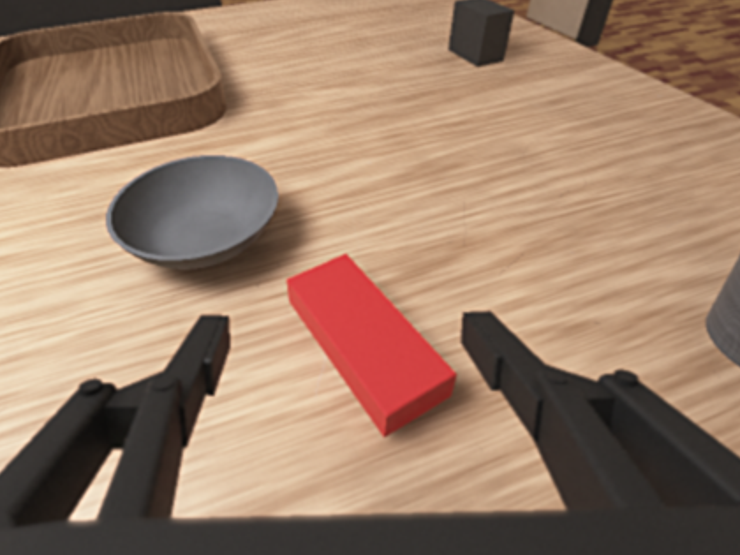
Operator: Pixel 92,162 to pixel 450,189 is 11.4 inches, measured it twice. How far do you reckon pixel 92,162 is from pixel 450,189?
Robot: Between pixel 92,162 and pixel 450,189, the distance is 11.4 inches.
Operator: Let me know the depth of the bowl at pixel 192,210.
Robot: Measured from the camera, the bowl at pixel 192,210 is 12.6 inches away.
